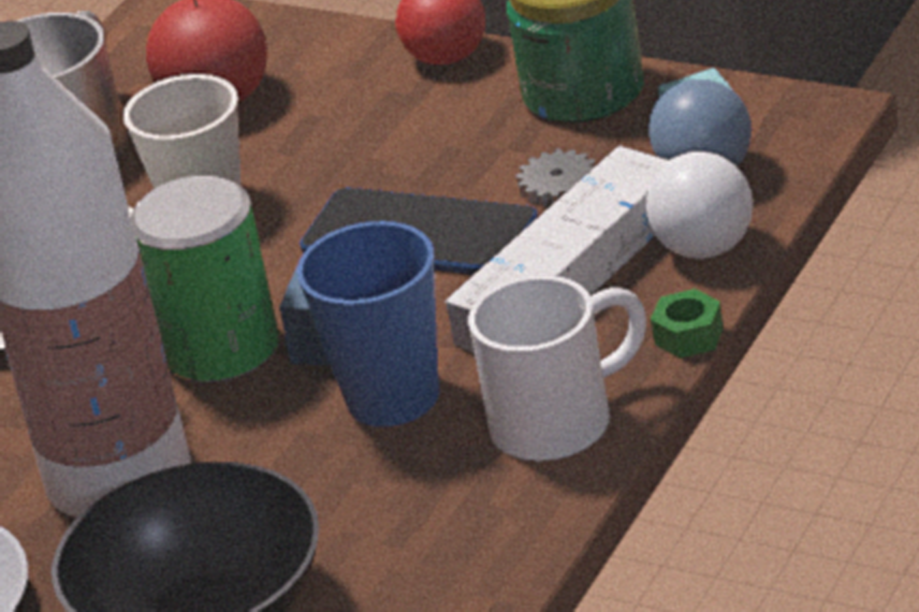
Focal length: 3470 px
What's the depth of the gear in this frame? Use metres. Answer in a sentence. The depth is 2.27 m.
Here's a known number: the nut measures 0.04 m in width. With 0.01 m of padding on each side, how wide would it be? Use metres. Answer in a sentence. It works out to 0.06 m.
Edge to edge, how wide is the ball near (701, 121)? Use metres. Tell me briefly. 0.06 m
